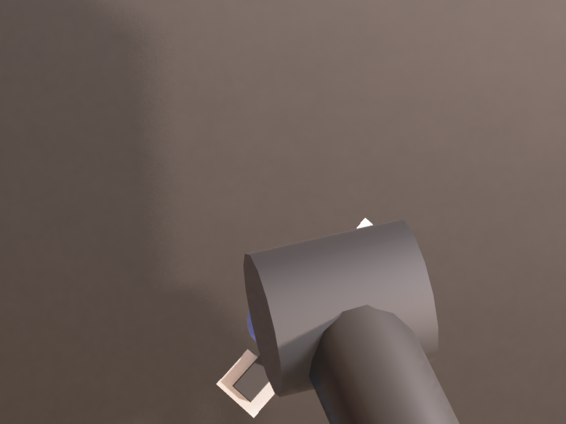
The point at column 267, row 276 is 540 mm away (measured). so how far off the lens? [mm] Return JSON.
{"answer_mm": 540}
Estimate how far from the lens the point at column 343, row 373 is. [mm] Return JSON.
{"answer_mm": 527}
